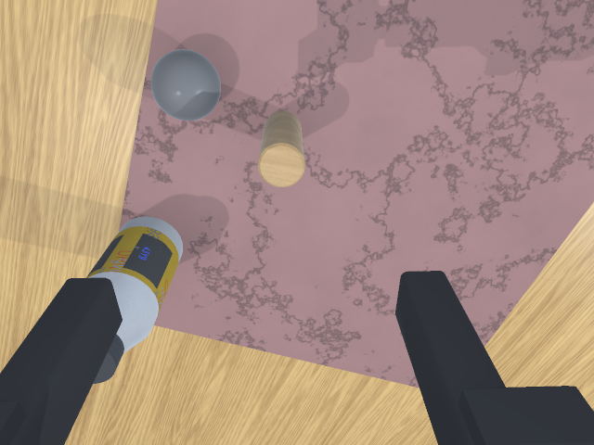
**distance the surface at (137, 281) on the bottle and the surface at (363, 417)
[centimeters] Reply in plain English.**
A straight line from the surface at (137, 281) on the bottle to the surface at (363, 417) would be 28.8 cm long.

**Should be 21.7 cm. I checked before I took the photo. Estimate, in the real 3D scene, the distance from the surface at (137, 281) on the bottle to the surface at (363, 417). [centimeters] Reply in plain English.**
Going straight from the surface at (137, 281) on the bottle to the surface at (363, 417) covers 21.7 cm.

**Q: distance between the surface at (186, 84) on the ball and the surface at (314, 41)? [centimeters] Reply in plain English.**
The 3D distance between the surface at (186, 84) on the ball and the surface at (314, 41) comes to 6.3 cm.

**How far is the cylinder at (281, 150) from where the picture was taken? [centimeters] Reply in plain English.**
The cylinder at (281, 150) has a depth from the camera of 16.3 cm.

